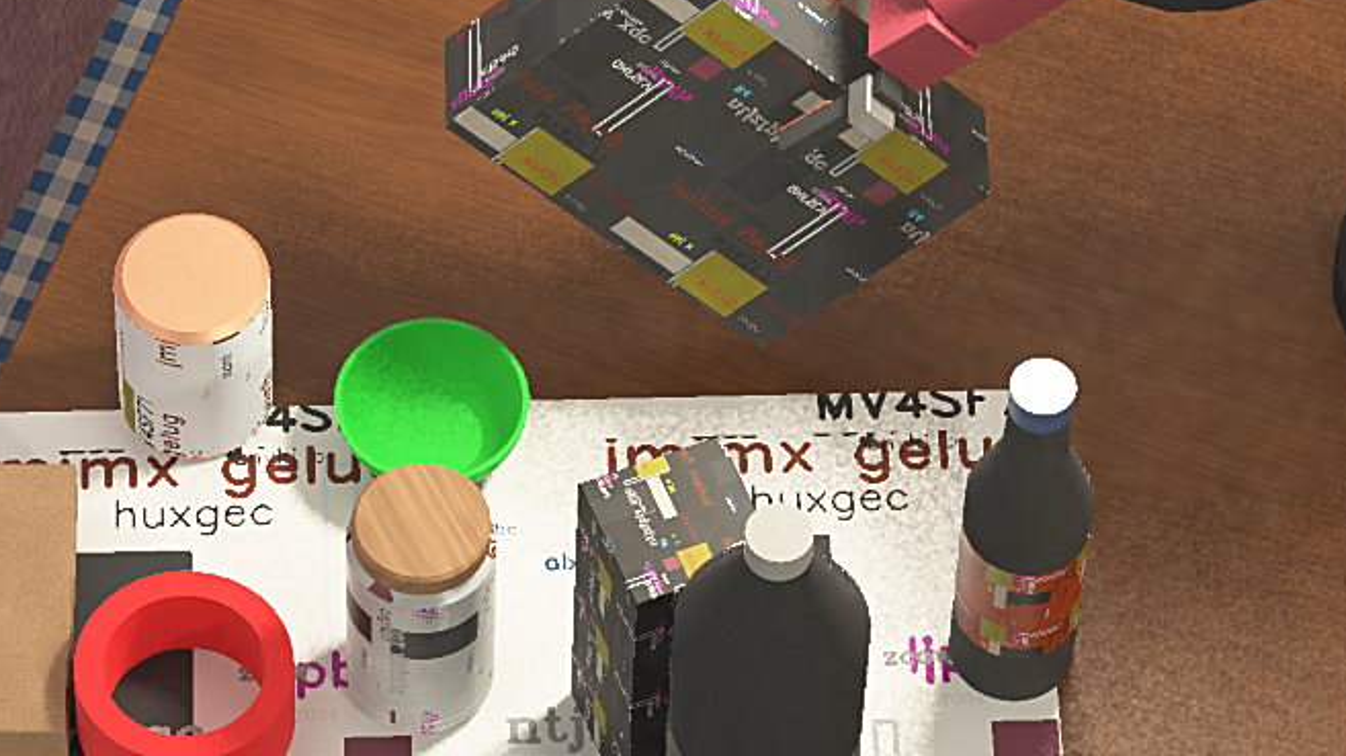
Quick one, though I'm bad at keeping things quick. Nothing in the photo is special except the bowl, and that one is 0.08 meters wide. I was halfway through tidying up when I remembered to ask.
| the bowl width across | 0.08 meters |
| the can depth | 3.27 meters |
